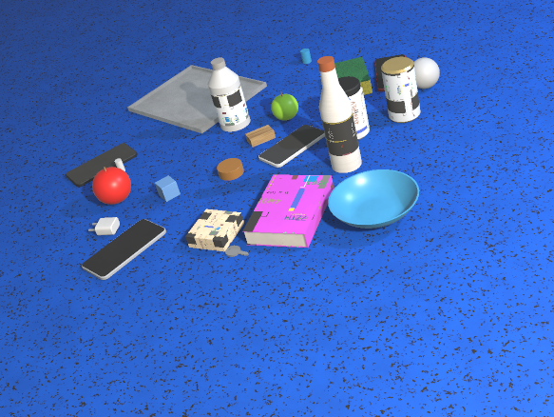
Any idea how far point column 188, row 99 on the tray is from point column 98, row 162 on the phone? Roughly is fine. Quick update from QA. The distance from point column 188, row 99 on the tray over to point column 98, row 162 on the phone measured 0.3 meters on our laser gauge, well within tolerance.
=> 0.3 meters
